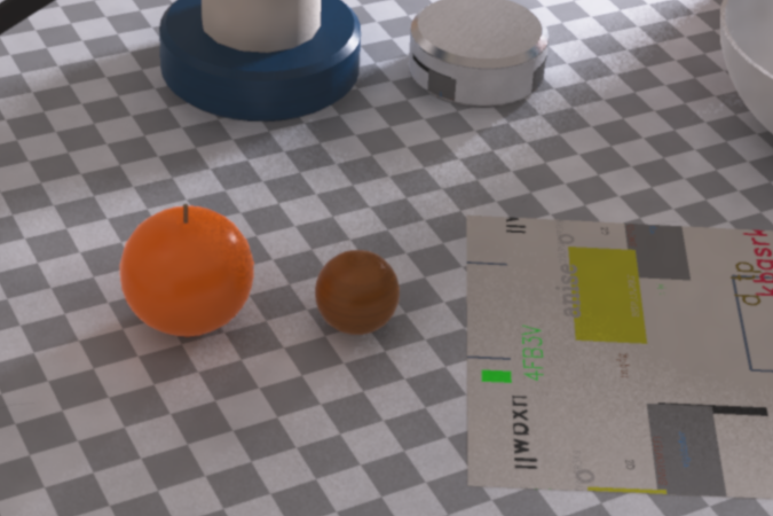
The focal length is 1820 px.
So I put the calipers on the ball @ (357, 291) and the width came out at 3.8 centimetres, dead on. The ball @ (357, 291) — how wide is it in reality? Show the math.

True span = 3.8 cm (given)
There's nothing to calculate: the width is 3.8 cm.
